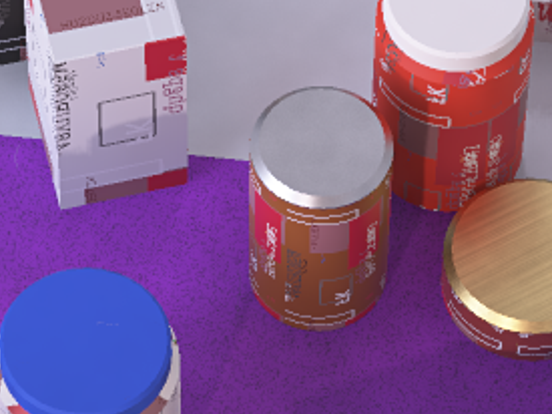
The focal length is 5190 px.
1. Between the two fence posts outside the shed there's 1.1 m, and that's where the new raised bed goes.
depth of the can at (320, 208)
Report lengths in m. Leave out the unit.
2.37
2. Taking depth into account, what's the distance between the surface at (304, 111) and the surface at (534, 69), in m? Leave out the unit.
0.2
